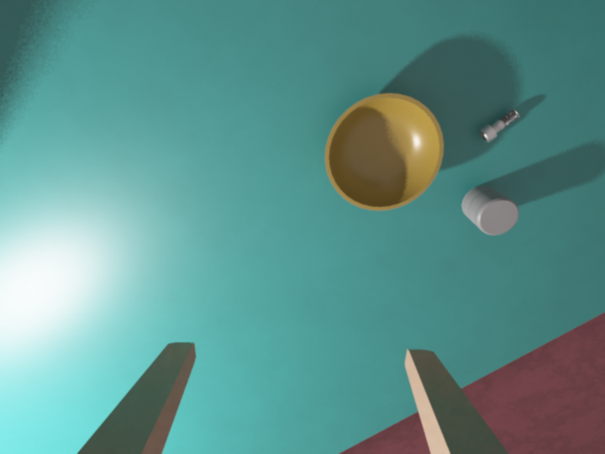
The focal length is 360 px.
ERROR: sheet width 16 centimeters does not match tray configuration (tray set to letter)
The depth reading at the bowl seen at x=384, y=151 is 28.7 centimeters.
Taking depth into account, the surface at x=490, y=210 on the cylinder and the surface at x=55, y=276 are 39 centimeters apart.
